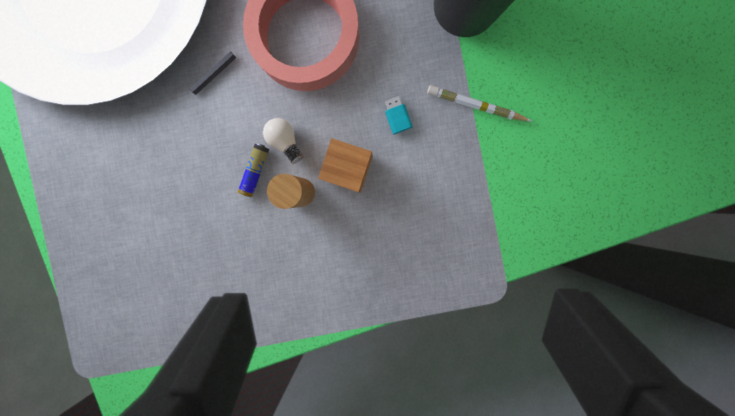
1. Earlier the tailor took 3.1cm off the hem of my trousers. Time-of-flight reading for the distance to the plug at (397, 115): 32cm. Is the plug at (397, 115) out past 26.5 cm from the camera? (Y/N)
Y
